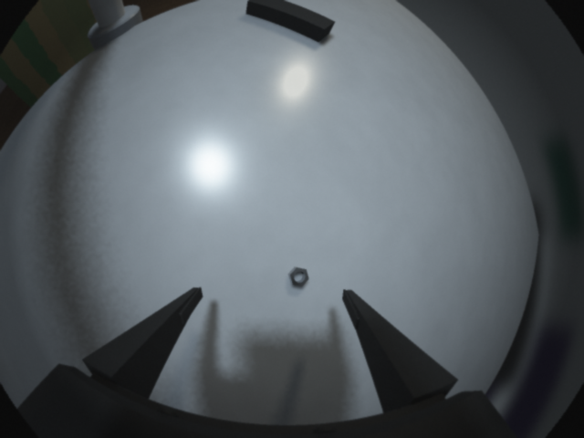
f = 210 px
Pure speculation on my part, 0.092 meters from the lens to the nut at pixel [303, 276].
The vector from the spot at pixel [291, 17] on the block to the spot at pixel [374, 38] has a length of 0.159 meters.
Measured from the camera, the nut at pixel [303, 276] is 0.15 meters away.
